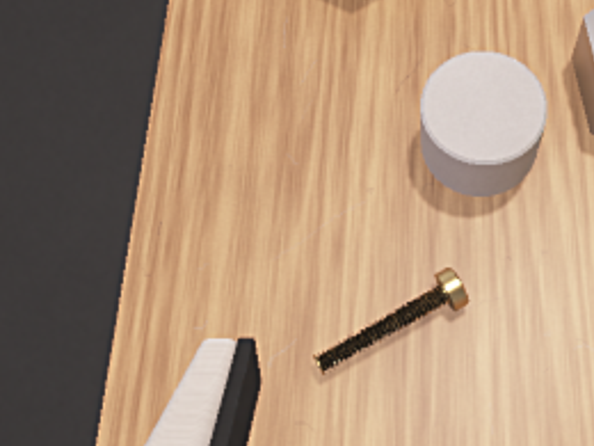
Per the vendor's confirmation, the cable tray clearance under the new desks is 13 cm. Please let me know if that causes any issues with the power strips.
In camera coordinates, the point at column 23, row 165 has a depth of 22.9 cm.
